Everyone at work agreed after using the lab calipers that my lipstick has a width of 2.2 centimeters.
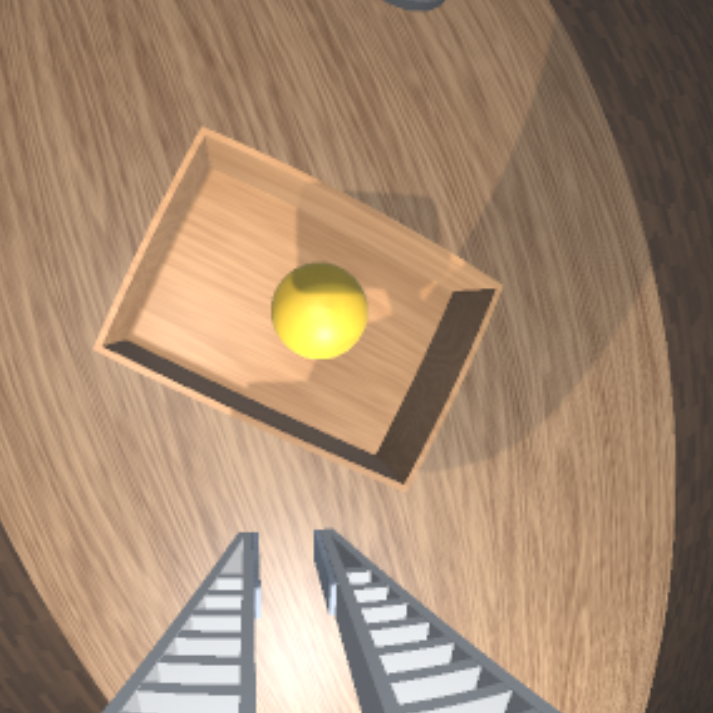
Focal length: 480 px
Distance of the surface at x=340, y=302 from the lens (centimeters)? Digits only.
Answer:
29.7
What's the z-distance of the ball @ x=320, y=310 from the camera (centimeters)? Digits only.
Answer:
29.3
